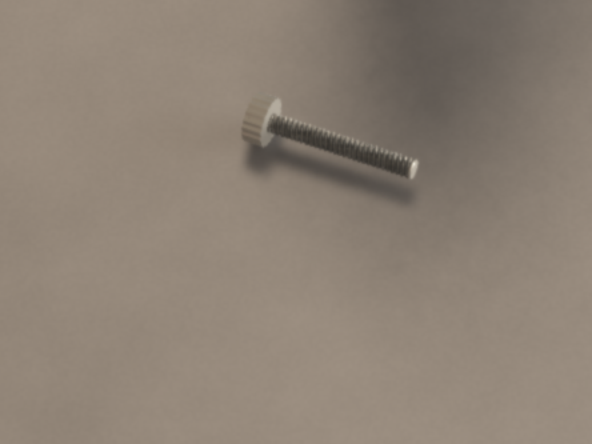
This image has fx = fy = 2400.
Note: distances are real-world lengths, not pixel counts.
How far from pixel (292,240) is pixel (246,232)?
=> About 0.9 cm apart.
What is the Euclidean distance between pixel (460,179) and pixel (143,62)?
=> Approximately 6.7 cm.
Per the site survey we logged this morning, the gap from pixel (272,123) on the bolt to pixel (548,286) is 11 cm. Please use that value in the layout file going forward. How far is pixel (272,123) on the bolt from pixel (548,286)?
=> It comes to 11 cm.
